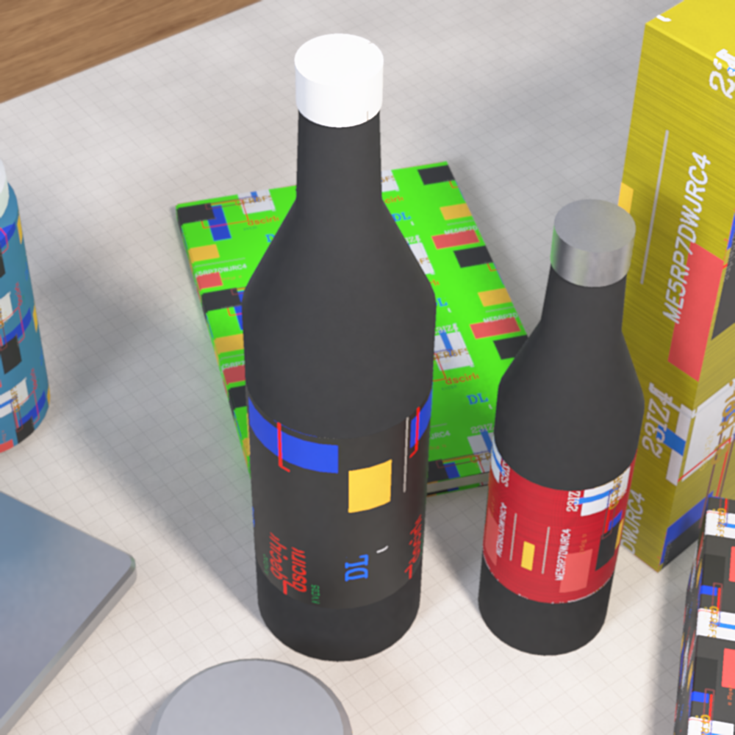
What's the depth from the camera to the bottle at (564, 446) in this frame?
About 688 millimetres
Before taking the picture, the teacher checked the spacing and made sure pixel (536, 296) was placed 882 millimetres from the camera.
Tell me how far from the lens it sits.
882 millimetres
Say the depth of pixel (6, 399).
About 778 millimetres
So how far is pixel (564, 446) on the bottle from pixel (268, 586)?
About 149 millimetres
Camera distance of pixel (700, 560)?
About 701 millimetres
